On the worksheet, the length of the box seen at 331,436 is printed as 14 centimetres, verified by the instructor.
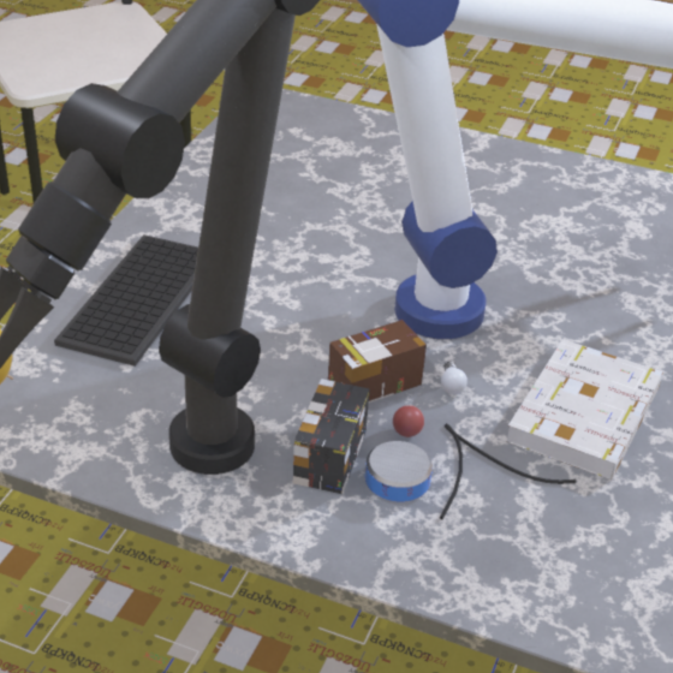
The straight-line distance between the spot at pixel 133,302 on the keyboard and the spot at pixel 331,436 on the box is 45 centimetres.
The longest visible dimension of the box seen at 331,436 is 14 centimetres.
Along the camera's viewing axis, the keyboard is 178 centimetres out.
